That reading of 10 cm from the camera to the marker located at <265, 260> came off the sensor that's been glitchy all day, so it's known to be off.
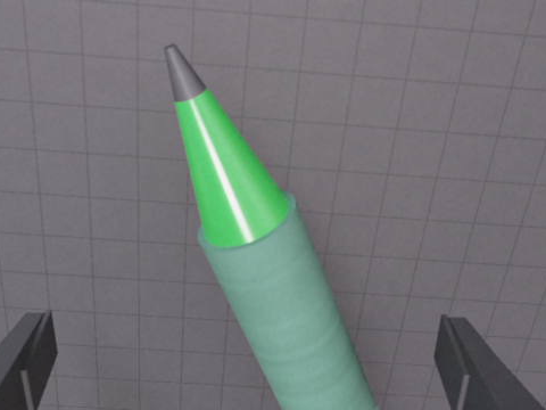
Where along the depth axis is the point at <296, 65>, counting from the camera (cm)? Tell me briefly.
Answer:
Relative to the camera, the point at <296, 65> sits at a depth of 11 cm.
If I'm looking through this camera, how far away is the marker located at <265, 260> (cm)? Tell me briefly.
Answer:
The camera sees the marker located at <265, 260> at a depth of 10.8 cm.
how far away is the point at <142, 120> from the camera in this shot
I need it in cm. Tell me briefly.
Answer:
Relative to the camera, the point at <142, 120> sits at a depth of 11.4 cm.
